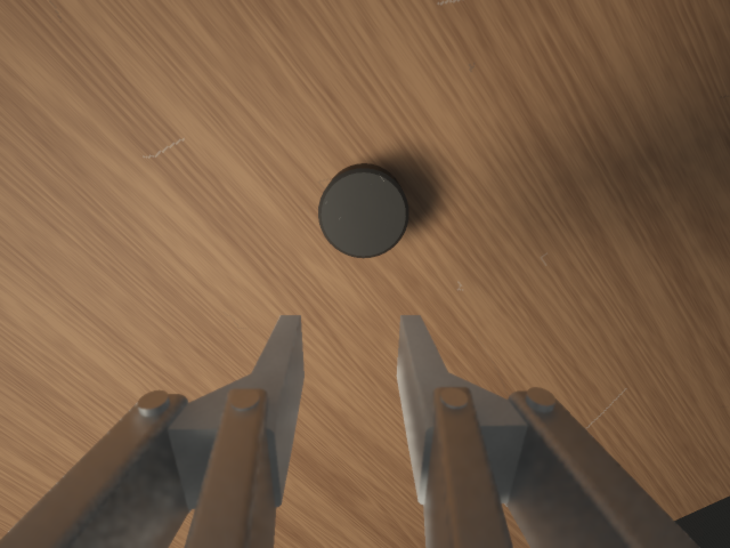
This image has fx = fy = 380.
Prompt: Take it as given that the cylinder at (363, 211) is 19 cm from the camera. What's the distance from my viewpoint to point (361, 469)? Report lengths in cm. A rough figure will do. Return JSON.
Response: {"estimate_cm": 29}

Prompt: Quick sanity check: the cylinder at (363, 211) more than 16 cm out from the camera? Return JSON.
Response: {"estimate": true}

